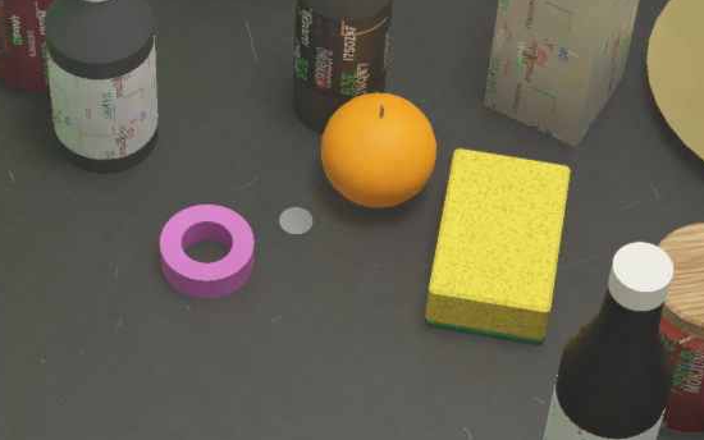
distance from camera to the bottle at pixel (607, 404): 1157 mm
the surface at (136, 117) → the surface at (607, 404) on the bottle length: 384 mm
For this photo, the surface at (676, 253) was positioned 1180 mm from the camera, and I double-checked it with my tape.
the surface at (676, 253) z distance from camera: 1180 mm
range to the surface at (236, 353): 1257 mm
